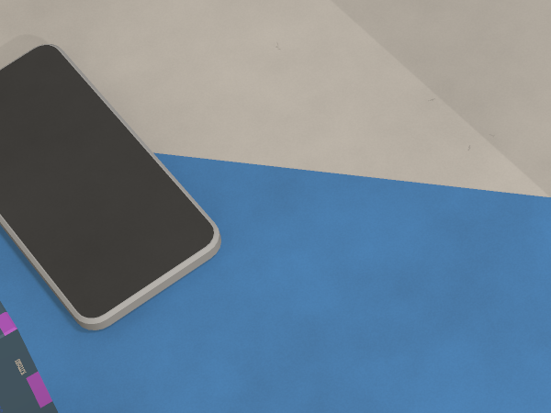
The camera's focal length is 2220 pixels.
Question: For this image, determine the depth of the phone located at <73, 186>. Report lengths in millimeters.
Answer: It's about 973 millimeters away.

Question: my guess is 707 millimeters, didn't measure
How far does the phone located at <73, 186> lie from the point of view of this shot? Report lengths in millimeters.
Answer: 973 millimeters, roughly.

